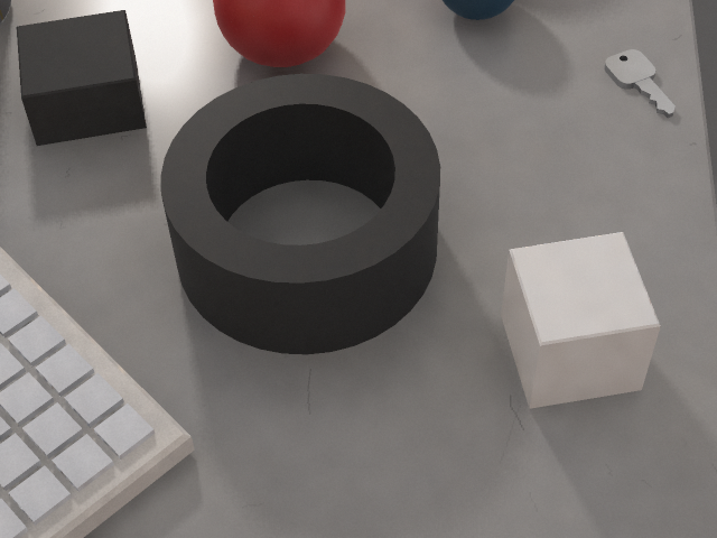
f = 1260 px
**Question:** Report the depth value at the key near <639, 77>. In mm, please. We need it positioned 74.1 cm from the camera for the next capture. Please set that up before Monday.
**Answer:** About 597 mm

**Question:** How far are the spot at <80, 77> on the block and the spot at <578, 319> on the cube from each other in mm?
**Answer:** About 251 mm

